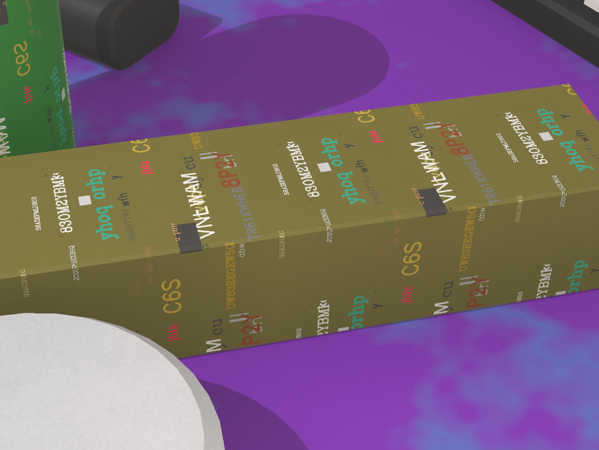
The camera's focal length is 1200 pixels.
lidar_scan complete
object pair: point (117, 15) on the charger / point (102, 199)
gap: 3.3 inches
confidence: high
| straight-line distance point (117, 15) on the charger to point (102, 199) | 3.3 inches |
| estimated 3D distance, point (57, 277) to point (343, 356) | 2.2 inches |
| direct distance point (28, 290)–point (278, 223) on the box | 1.7 inches |
